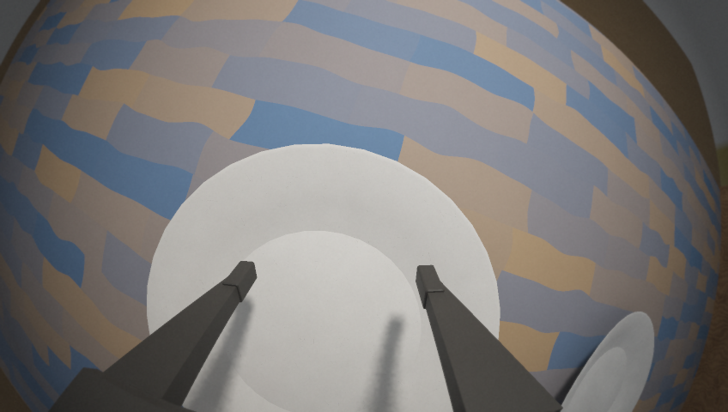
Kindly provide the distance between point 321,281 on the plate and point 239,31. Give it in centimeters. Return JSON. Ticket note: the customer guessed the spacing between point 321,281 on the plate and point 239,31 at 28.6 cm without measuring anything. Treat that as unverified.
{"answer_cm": 22}

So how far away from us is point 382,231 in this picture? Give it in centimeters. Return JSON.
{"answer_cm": 17.3}

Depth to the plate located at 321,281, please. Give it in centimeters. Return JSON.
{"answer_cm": 16.9}

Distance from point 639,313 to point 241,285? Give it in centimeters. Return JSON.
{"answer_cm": 37.4}

